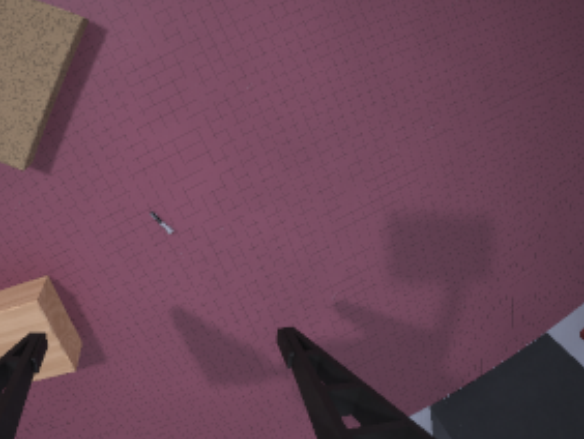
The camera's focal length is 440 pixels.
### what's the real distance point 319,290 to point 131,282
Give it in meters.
0.138 meters

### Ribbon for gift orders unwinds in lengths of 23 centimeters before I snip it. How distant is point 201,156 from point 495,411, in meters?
1.51 meters

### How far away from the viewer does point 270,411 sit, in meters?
0.36 meters

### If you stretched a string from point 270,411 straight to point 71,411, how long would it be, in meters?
0.171 meters

